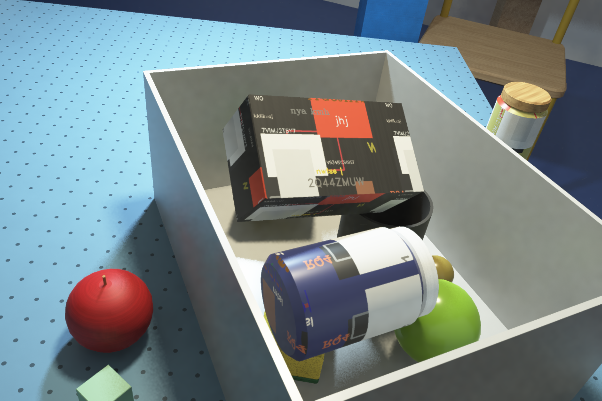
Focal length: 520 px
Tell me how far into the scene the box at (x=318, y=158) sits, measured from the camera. Looks like 0.42 metres.
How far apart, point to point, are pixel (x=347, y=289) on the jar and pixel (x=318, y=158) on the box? It comes to 0.112 metres.
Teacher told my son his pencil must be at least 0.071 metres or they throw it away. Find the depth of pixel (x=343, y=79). Roughly 0.642 metres.
